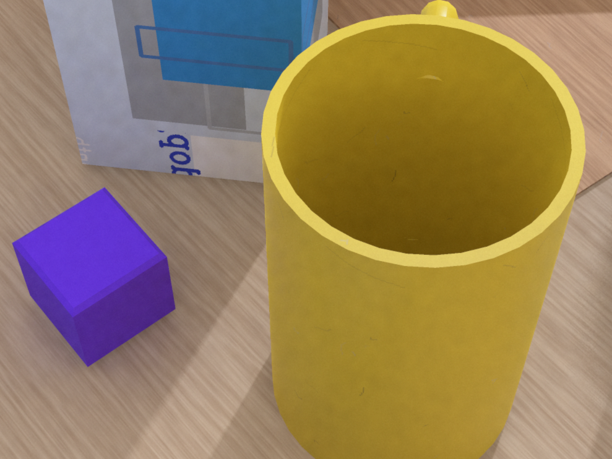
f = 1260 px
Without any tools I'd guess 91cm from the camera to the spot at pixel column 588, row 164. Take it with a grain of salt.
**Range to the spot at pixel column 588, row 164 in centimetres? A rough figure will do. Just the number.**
41

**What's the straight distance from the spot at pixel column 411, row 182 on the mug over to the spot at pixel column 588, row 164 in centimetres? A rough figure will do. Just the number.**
9

